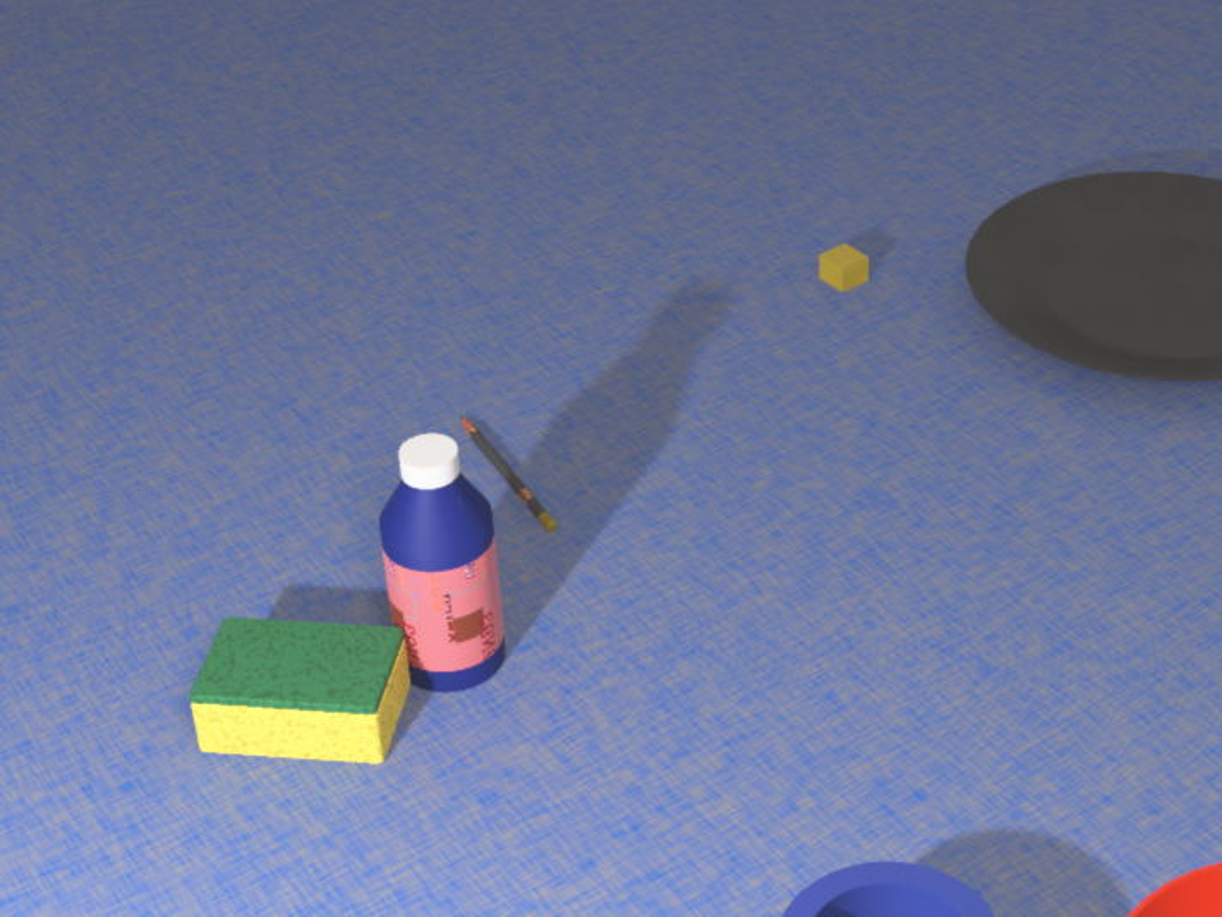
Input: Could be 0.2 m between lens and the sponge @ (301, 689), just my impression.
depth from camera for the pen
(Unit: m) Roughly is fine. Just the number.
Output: 1.4
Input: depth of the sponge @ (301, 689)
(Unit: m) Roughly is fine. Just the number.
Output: 1.2
